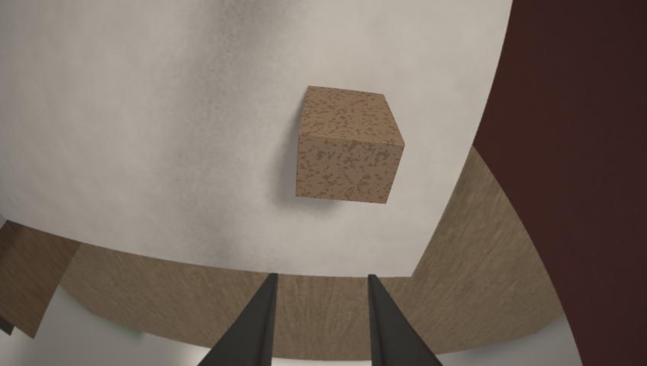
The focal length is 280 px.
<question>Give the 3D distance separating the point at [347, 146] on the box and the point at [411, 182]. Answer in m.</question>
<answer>approximately 0.169 meters</answer>
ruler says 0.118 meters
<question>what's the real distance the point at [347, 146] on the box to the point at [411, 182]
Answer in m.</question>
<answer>0.118 meters</answer>
